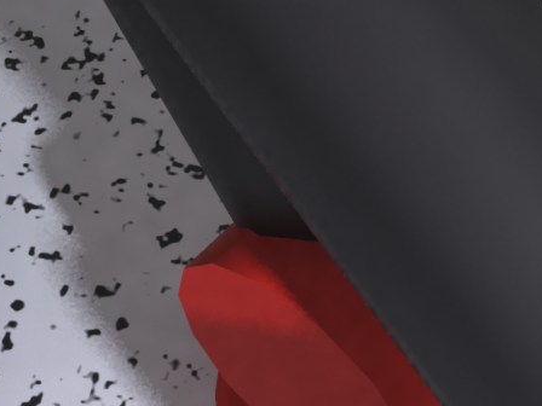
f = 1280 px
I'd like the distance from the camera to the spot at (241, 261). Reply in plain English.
About 32.2 cm from the camera.
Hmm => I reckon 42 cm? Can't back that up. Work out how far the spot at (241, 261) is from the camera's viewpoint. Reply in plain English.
32.2 cm, roughly.
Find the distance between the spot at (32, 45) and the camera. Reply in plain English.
Roughly 55.4 cm from the viewpoint.
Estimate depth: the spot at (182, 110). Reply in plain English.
About 31.3 cm from the camera.
